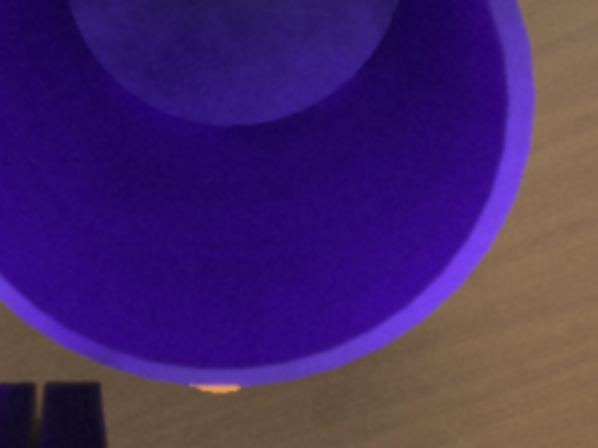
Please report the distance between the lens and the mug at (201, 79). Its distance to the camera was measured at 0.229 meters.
0.229 meters
